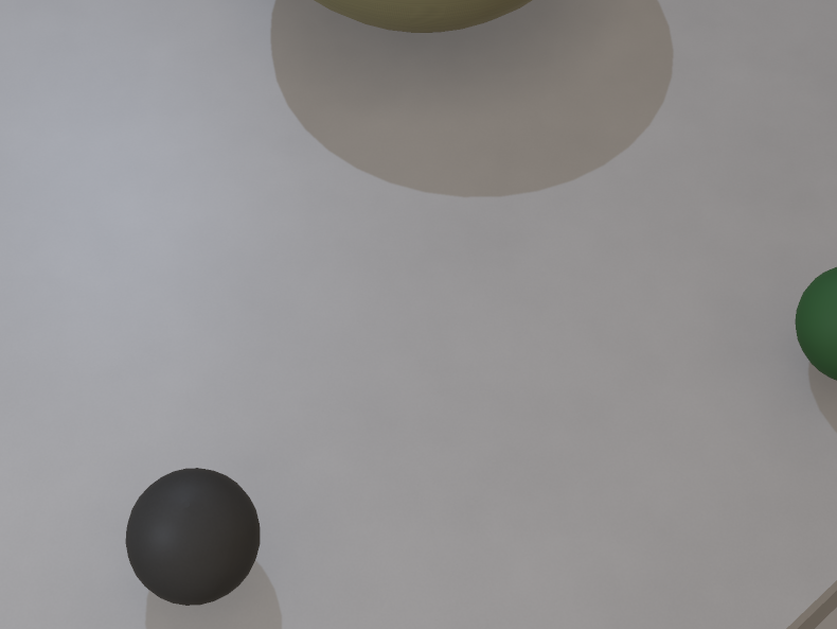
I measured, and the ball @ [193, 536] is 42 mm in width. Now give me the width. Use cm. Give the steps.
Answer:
Actual size = 4.2 cm (your figure)
There's nothing to calculate: the width is 4.2 cm.
